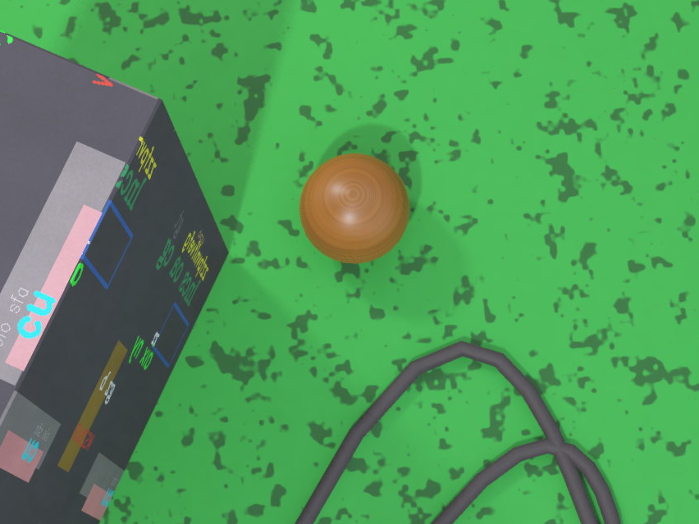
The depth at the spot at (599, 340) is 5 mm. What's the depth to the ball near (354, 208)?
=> 692 mm
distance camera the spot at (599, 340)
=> I think there's been a mix-up: it looks like 720 mm, not 5 mm.
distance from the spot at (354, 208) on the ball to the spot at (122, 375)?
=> 112 mm
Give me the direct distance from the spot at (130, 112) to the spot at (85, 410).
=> 120 mm
